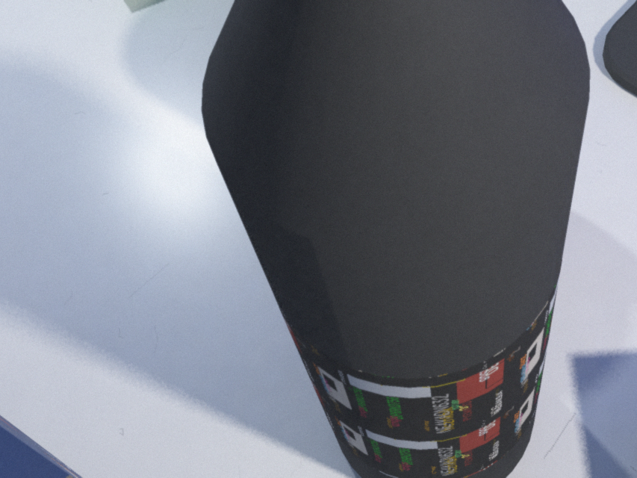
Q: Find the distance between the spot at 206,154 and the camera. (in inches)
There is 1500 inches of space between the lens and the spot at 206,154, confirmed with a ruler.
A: Roughly 19.8 inches. The 1500 inches figure must have the wrong number or unit.
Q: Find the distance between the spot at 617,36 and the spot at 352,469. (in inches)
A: 10 inches
